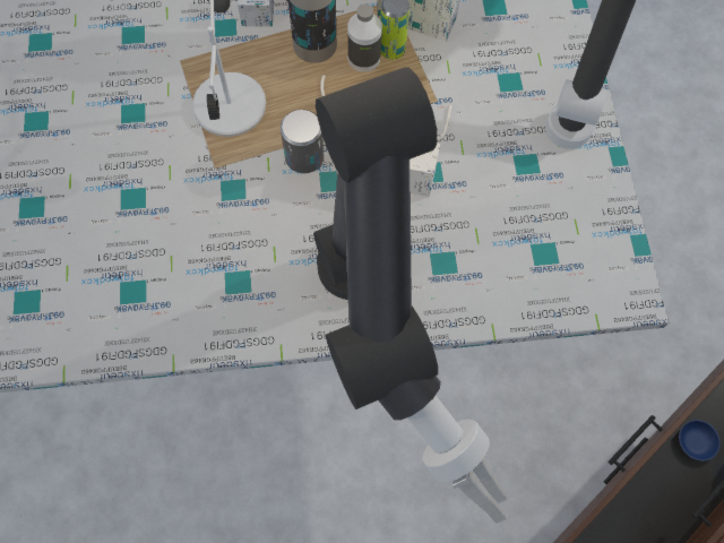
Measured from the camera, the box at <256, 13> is 1578 millimeters away.
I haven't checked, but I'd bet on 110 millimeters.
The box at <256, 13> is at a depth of 1578 millimeters.
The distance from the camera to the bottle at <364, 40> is 1486 millimeters.
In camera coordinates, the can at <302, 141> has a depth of 1393 millimeters.
